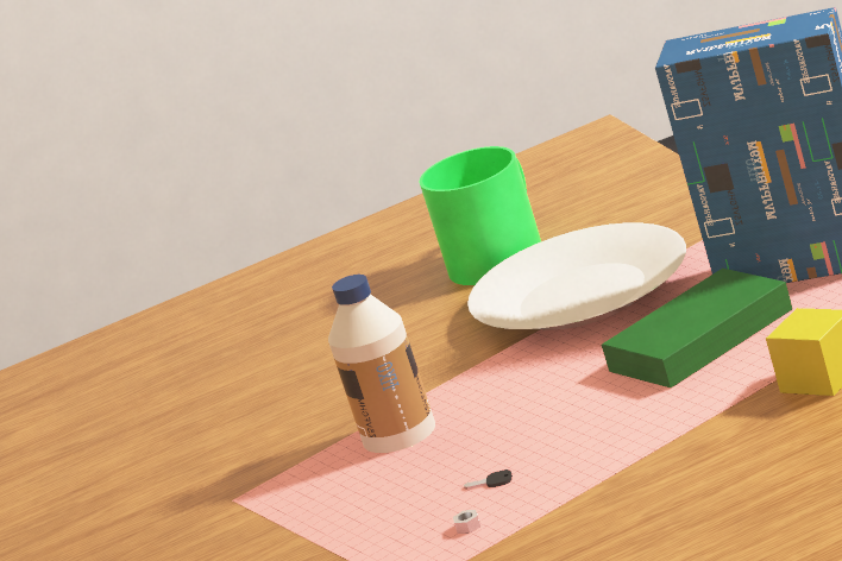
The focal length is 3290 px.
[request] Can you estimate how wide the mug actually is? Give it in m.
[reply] I'd say 0.09 meters.
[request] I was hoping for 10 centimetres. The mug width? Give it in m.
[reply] 0.09 meters wide.
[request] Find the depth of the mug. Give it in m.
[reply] 2.99 meters or so.
